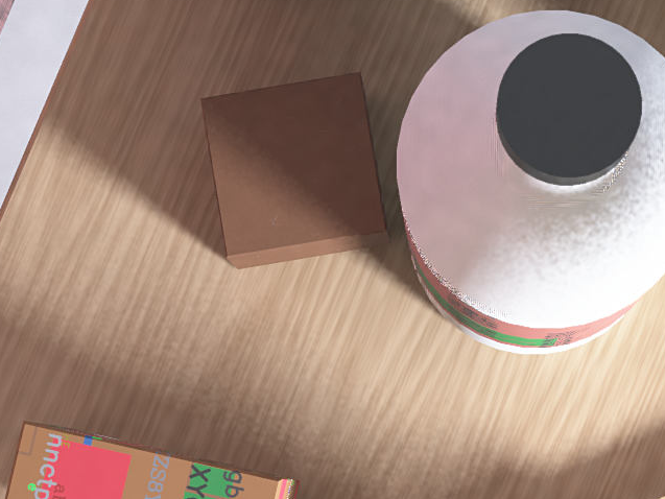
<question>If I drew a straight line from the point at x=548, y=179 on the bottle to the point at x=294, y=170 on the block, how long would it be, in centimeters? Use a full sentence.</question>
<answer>The straight-line distance between the point at x=548, y=179 on the bottle and the point at x=294, y=170 on the block is 25.6 centimetres.</answer>
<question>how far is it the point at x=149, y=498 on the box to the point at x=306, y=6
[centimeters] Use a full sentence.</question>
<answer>Between the point at x=149, y=498 on the box and the point at x=306, y=6, the distance is 18.1 centimetres.</answer>
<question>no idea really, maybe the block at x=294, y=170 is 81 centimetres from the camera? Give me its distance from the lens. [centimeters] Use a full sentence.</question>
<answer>Measured from the camera, the block at x=294, y=170 is 88.3 centimetres away.</answer>
